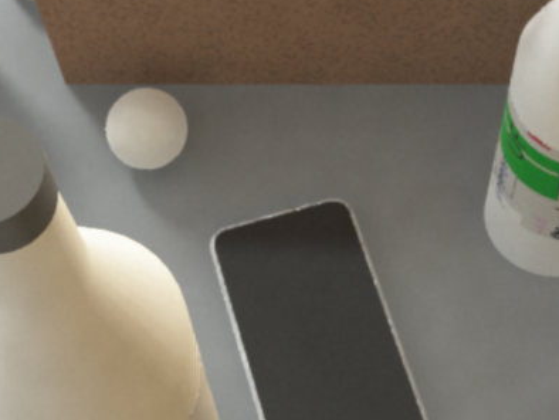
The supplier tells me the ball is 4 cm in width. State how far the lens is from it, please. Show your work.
Actual size ≈ 4.0 cm (given)
Endpoints: (107, 128), (186, 128)
Size in the image = 186 - 107 = 79 px
Focal length ≈ 1320 px
Depth = focal length × actual size / size in the image = 1320 × 4.0 / 79 = 66.8 cm
